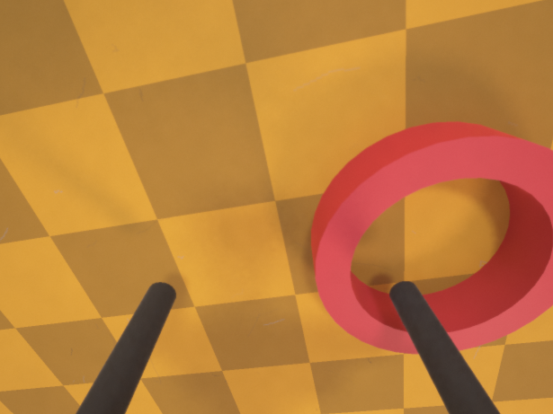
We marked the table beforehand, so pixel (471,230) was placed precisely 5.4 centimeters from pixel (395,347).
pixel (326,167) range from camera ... 10.2 centimeters.
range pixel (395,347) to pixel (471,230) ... 5.4 centimeters.
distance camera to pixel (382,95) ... 9.1 centimeters.
